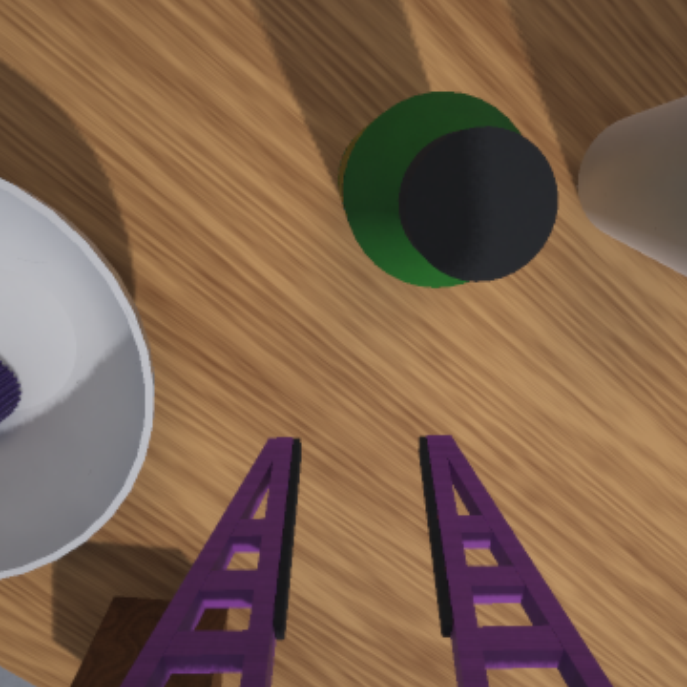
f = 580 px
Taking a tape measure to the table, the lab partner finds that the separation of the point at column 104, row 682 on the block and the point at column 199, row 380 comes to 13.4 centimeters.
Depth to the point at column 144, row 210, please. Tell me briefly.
The camera is 25.1 centimeters from the point at column 144, row 210.
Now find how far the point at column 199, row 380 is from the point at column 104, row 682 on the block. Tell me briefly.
13.4 centimeters, as you mentioned.
